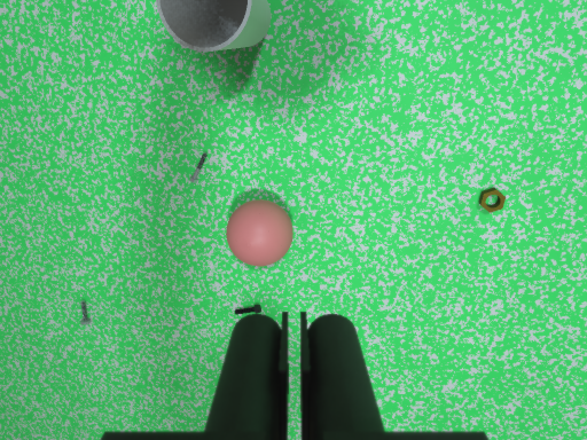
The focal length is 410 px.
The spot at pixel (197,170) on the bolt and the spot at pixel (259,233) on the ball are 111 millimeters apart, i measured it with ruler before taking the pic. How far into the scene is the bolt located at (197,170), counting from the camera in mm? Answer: It's 429 millimeters away.
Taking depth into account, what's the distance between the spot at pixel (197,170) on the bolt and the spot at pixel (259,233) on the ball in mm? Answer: I get 111 millimeters.
